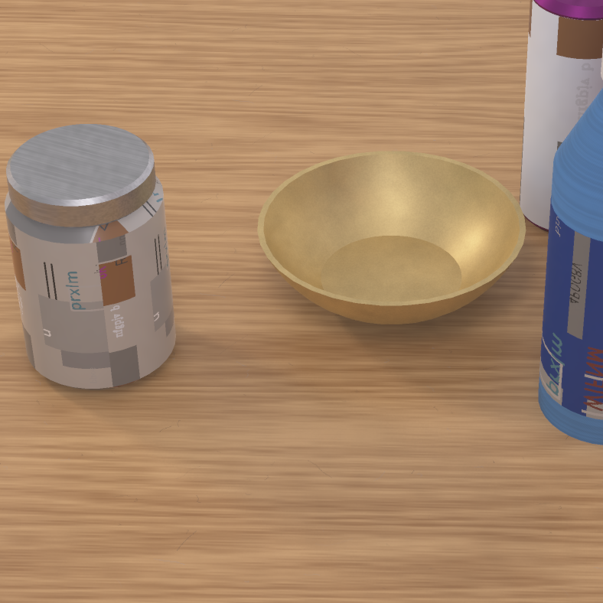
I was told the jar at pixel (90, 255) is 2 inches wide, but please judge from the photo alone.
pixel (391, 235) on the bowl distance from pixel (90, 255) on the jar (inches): 7.8
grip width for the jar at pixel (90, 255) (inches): 2.7
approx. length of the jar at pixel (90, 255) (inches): 4.8
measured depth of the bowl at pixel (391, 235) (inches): 37.9
